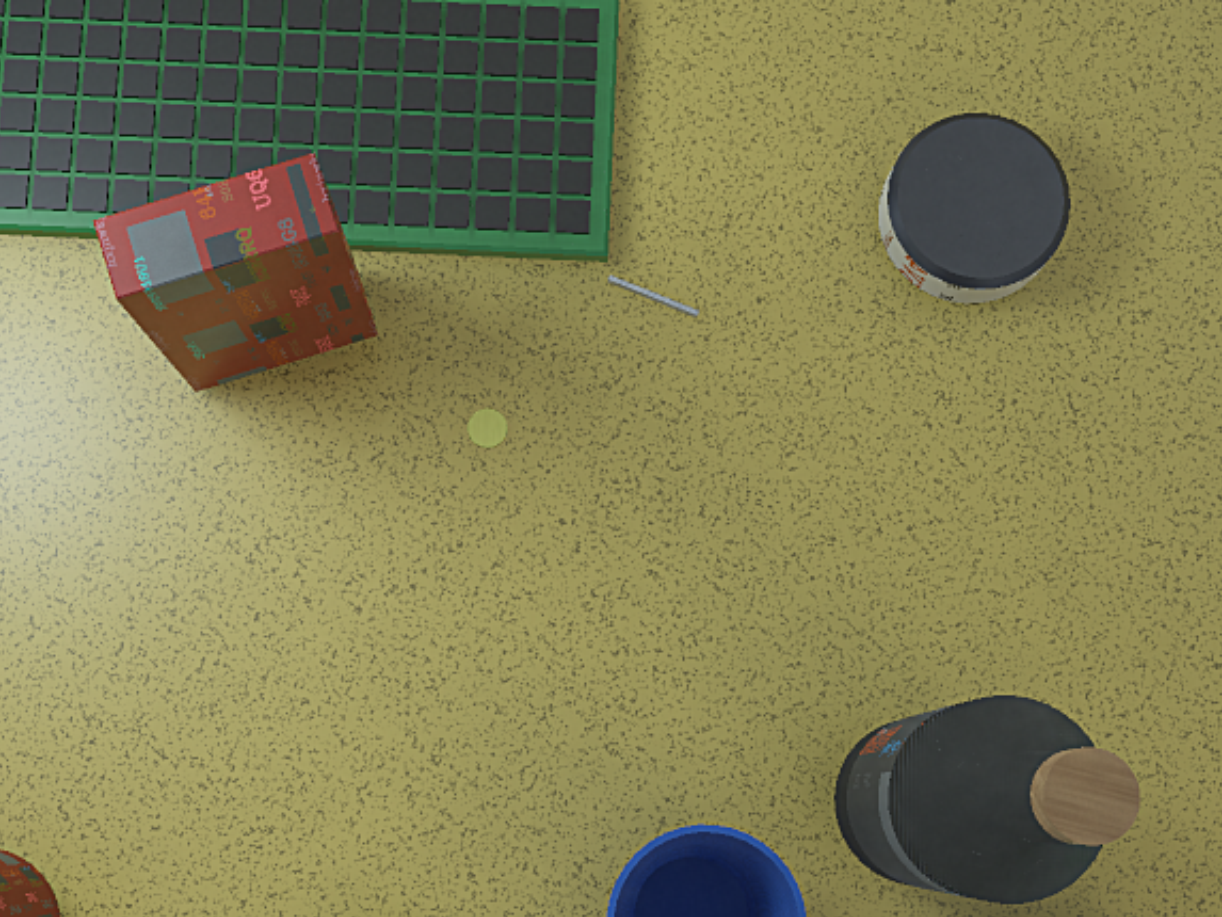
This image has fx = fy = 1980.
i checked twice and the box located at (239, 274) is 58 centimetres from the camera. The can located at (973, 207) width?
6.5 centimetres wide.
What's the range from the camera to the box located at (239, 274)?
You said it's 58 centimetres.
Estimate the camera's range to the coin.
That's 68.9 centimetres.
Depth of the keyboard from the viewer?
The depth is 69.6 centimetres.
